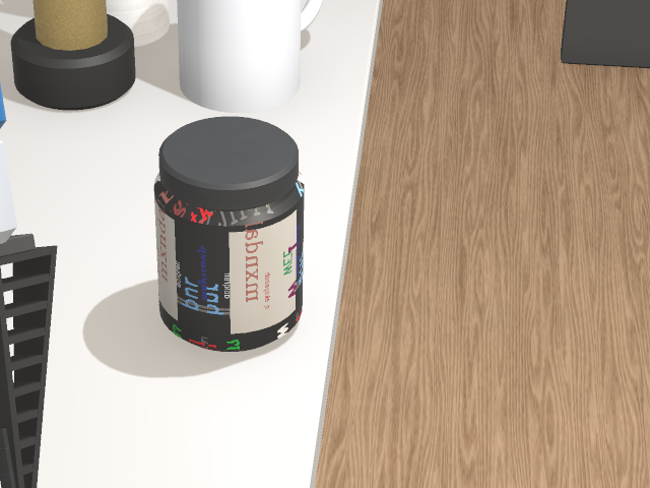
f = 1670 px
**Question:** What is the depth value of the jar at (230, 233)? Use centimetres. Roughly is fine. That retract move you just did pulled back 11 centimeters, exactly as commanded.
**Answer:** 78 centimeters

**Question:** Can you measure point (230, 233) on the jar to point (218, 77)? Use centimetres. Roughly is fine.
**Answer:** 25 centimeters

